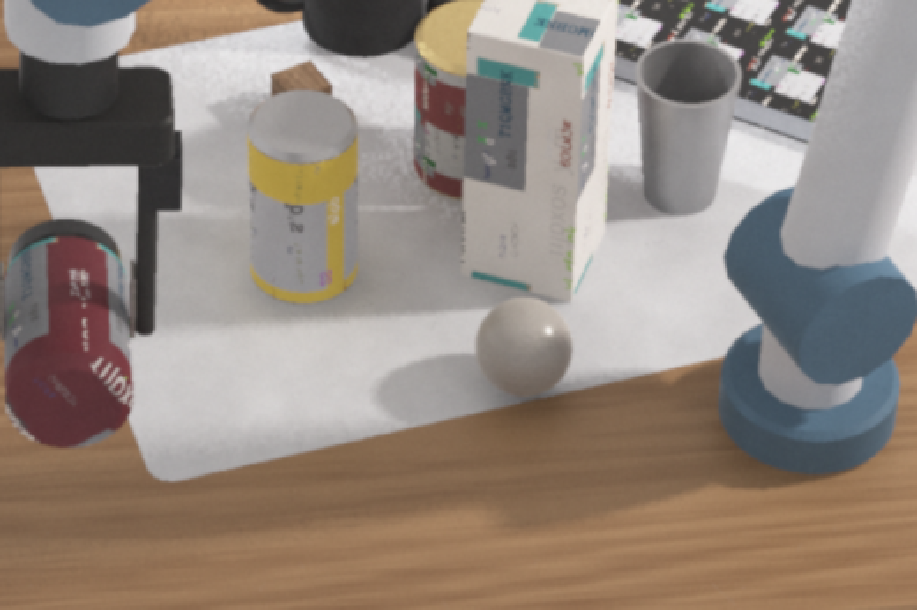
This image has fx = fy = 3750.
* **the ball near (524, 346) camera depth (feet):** 7.2
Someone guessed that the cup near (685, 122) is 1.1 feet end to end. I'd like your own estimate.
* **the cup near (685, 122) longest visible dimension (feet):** 0.4
